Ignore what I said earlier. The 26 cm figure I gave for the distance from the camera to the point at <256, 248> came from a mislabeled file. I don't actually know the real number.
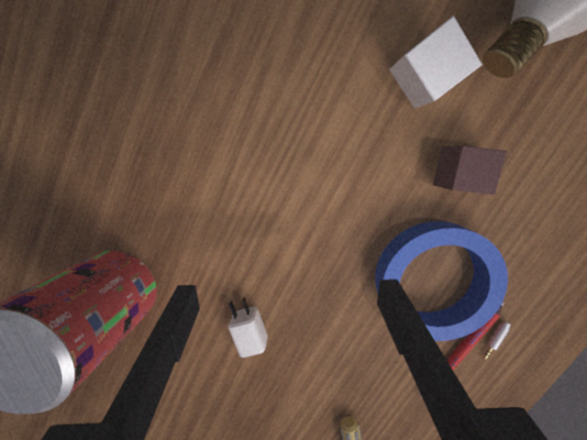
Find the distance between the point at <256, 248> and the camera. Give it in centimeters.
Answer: around 26.4 cm
